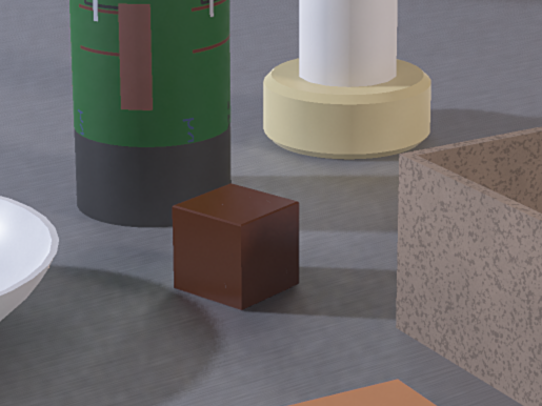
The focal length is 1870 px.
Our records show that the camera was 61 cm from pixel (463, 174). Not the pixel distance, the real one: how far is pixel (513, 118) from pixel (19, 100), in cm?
Roughly 22.8 cm.
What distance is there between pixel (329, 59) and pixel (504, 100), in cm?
Roughly 11.7 cm.
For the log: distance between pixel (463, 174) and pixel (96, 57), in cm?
Roughly 15.8 cm.
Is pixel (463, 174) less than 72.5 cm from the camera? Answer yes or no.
Yes.
